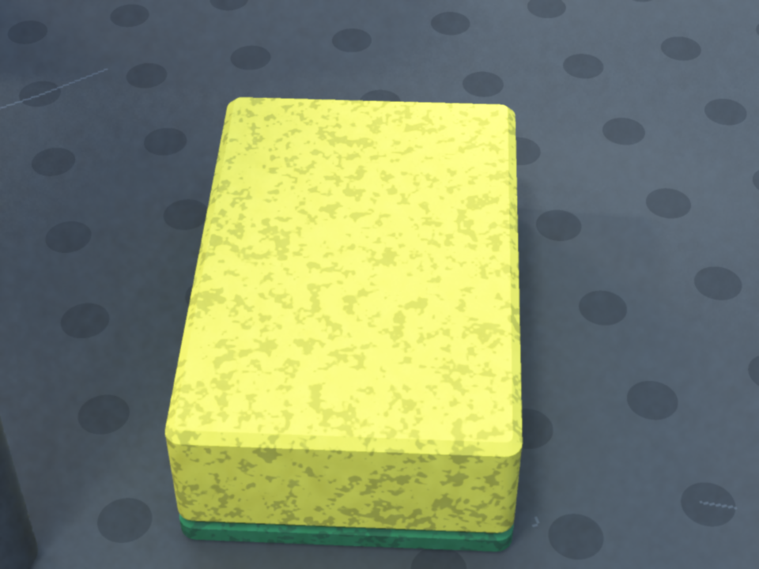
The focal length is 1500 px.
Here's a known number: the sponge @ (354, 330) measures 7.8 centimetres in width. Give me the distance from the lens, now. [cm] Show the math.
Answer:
True span = 7.8 cm (as stated)
Edge pixels: (186, 319), (518, 328)
Span in the image = sqrt((518 - 186)**2 + (328 - 319)**2) = 332 px
Distance = focal length * true span / span in the image = 1500 * 7.8 / 332 = 35.2 cm
